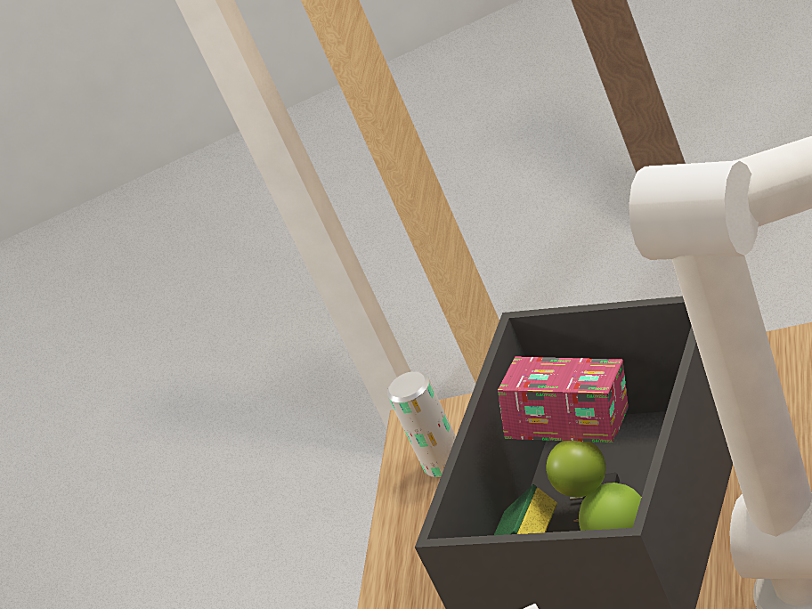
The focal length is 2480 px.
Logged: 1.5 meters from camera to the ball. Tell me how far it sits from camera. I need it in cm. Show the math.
Depth ~ 150.0 cm (given)
Answer: 150.0 cm
